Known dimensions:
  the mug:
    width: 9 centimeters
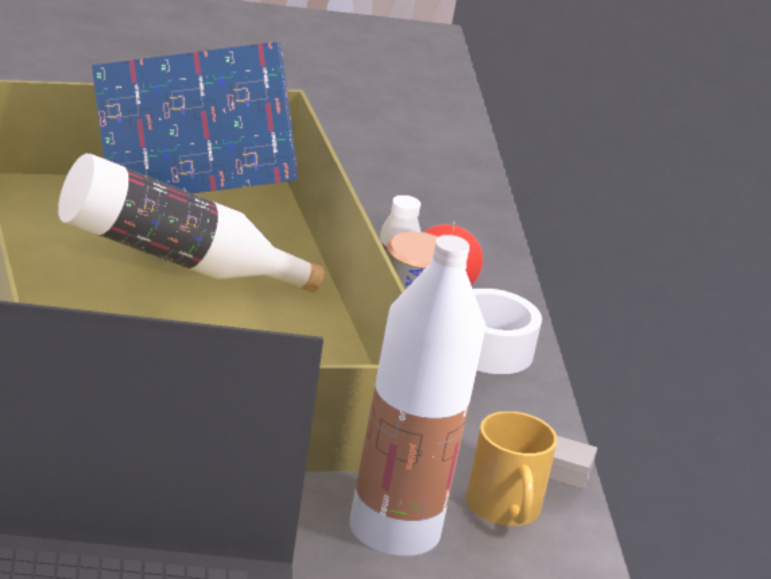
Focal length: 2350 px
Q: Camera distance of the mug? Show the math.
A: True size ≈ 9.0 cm (your figure)
Edges: (474, 460), (548, 476)
Apparent size = √((548 - 474)² + (476 - 460)²) = 76 px
Depth = focal length × true size / apparent size = 2350 × 9.0 / 76 = 278.3 cm
